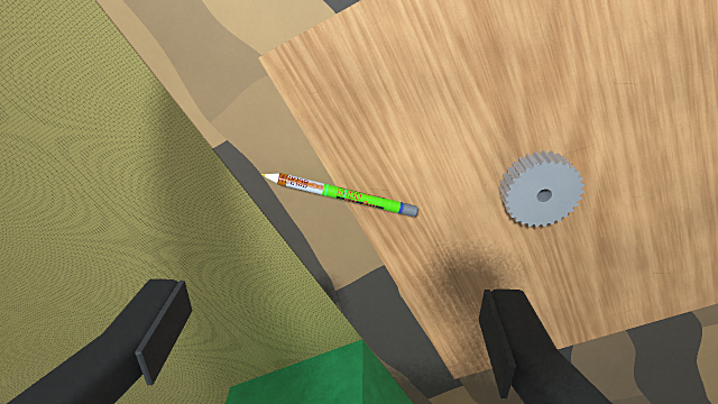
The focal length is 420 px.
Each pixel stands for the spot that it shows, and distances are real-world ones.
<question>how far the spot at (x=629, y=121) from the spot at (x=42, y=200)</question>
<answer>Approximately 140.7 centimeters.</answer>
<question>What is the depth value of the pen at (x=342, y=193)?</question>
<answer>Estimated at 28.8 centimeters.</answer>
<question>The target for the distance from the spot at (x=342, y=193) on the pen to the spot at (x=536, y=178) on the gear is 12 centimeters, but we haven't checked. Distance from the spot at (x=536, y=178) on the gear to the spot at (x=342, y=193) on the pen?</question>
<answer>~12.6 centimeters</answer>
